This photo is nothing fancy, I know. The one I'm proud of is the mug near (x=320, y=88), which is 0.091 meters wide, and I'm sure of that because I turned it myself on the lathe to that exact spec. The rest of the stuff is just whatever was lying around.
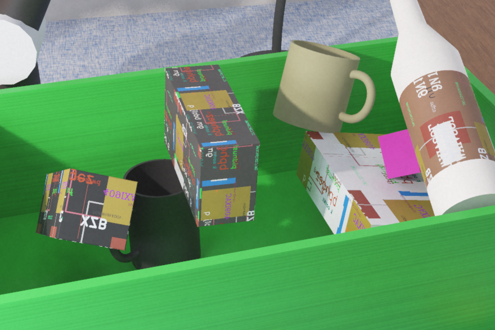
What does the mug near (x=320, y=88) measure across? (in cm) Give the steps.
True size ≈ 9.1 cm (from the question)
There's nothing to calculate: the width is 9.1 cm.
